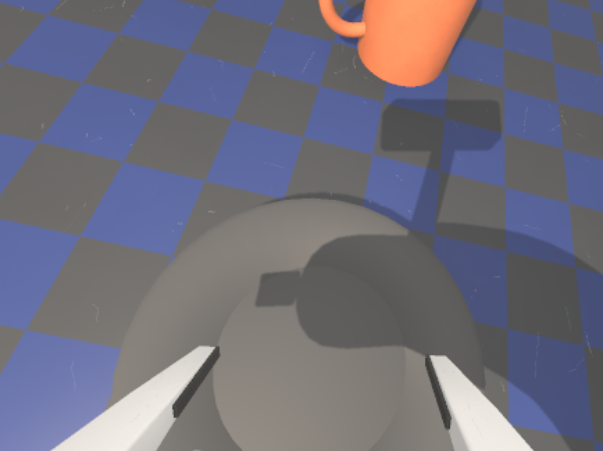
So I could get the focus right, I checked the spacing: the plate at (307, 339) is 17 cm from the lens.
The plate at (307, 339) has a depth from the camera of 17 cm.
